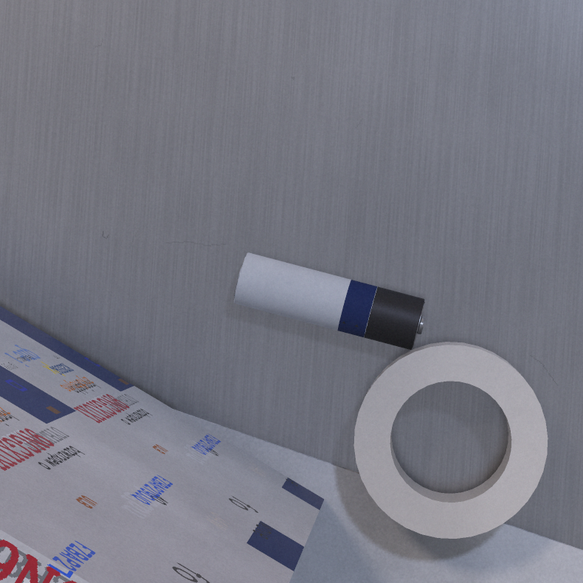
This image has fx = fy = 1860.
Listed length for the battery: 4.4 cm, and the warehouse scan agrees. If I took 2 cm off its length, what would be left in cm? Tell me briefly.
That comes to 2.4 cm.
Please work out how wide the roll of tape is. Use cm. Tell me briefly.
The width of the roll of tape is 4.4 cm.
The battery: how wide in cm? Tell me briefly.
For the battery, the width is 1.2 cm.
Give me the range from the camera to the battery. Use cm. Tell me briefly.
The camera is separated from the battery by 43 cm.
